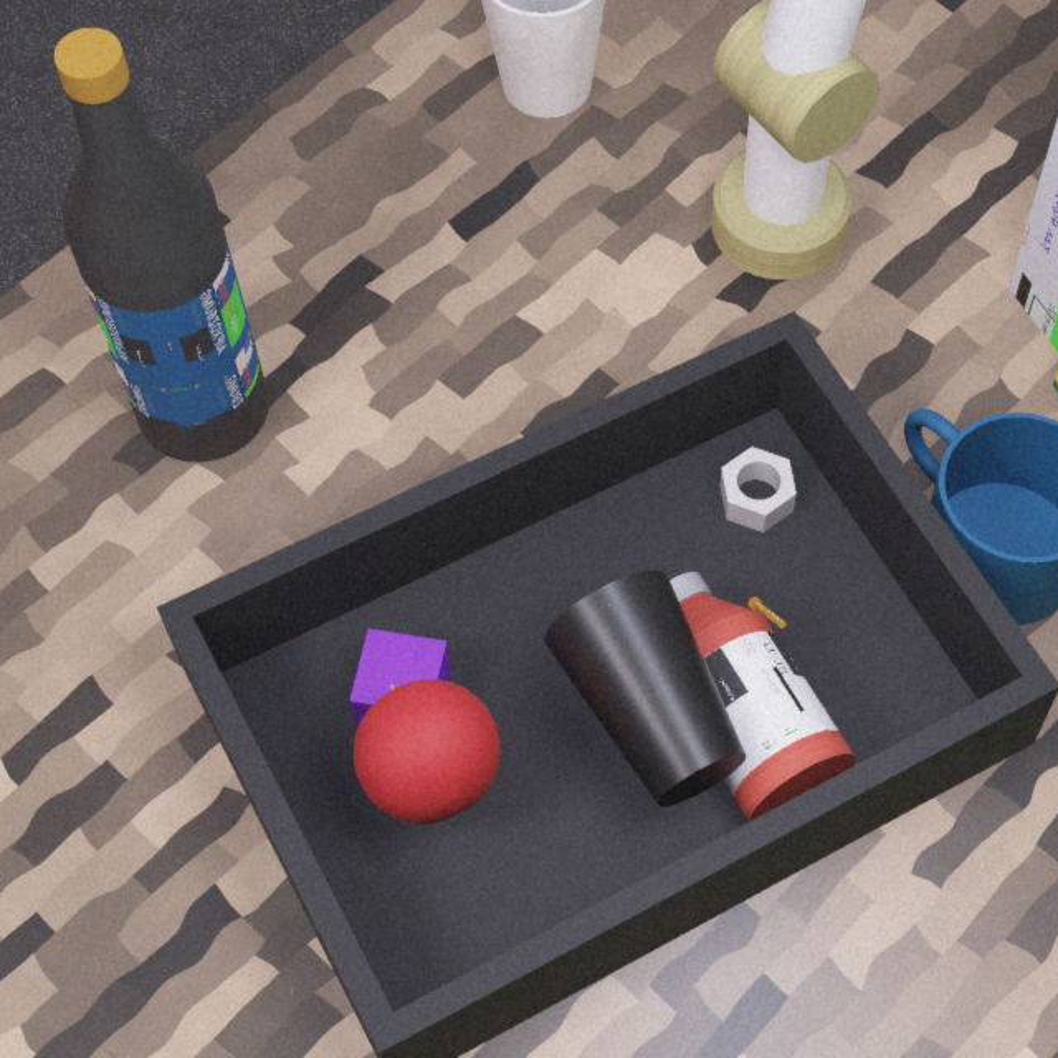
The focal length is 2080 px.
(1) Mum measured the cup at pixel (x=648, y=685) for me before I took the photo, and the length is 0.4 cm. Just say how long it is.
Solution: About 11.3 cm, going by the photo. Is 0.4 cm a typo?
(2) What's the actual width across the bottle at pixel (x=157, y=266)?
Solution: 7.4 cm
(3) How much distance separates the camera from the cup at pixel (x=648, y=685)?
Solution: 101.4 cm
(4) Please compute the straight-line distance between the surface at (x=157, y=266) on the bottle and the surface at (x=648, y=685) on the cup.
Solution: 31.7 cm
